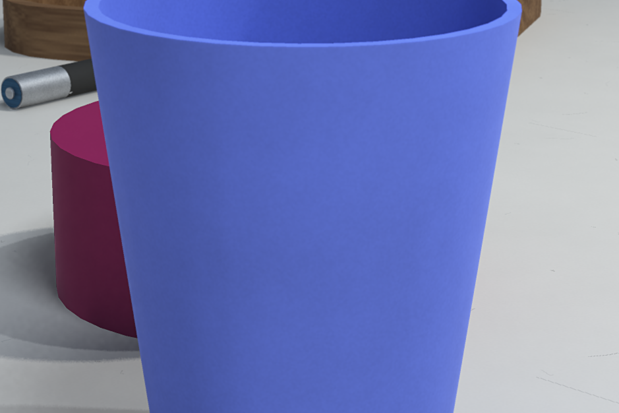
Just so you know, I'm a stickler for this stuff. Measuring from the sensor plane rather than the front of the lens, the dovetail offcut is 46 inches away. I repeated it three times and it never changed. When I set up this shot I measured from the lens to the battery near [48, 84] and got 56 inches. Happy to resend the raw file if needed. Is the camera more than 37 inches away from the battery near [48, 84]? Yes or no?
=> yes
